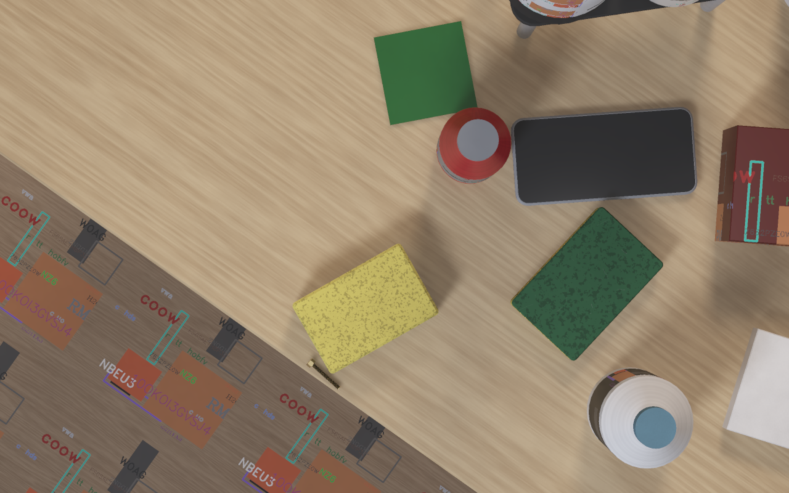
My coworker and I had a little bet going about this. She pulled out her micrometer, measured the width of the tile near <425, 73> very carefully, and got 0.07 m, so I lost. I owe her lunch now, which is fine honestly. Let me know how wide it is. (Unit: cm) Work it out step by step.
True size = 7.0 cm, as given
Answer: 7.0 cm
